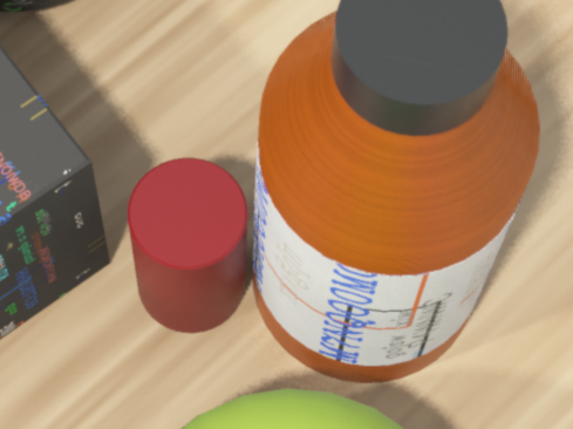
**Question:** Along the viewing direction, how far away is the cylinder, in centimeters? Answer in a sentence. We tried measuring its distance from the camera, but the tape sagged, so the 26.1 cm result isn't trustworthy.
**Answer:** The z-distance from the camera to the cylinder is 35.7 cm.

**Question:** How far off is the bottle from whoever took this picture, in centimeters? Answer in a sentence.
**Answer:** The depth of the bottle is 29.9 cm.

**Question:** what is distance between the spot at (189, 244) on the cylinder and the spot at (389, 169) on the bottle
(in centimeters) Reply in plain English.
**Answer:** Straight-line distance, the spot at (189, 244) on the cylinder to the spot at (389, 169) on the bottle: 7.1 cm.

